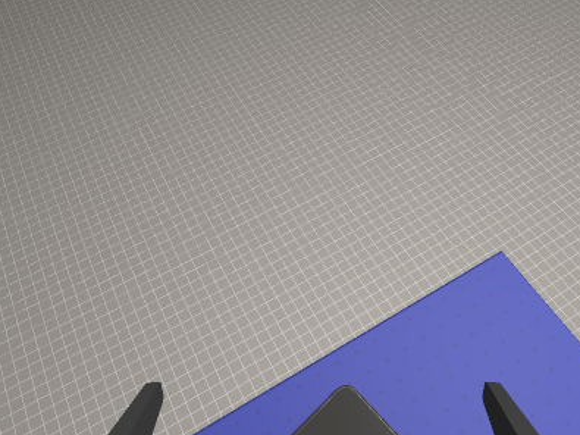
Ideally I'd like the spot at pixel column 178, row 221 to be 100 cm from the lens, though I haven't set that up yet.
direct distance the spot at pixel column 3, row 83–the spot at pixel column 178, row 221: 93.3 cm
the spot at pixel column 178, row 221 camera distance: 133.8 cm
